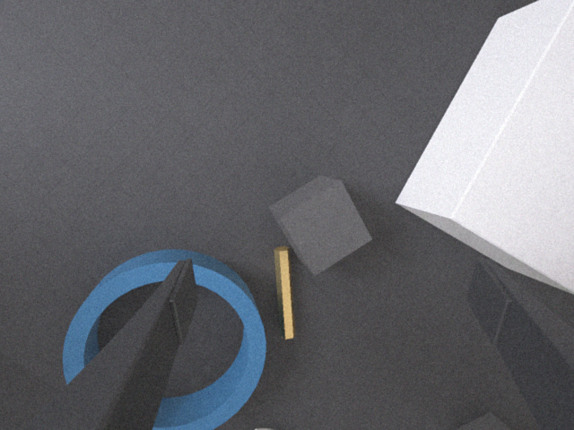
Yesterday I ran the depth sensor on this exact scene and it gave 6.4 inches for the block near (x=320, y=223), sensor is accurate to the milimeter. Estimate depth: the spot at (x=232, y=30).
6.7 inches.
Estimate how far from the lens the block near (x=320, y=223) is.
6.4 inches.
